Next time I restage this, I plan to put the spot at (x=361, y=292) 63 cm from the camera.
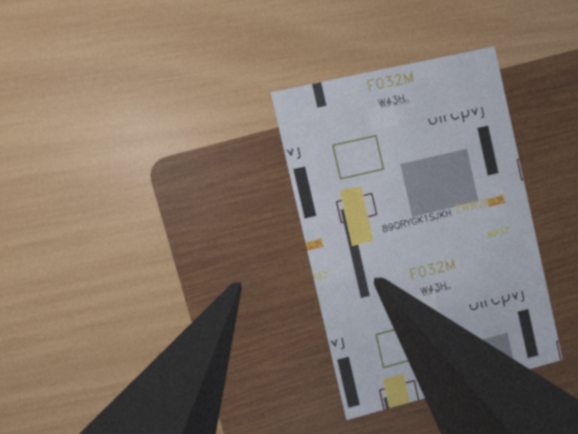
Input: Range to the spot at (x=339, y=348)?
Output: 21.4 cm
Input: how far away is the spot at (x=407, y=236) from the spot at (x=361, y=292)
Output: 6.5 cm
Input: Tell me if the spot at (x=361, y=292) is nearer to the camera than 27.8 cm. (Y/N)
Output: Y
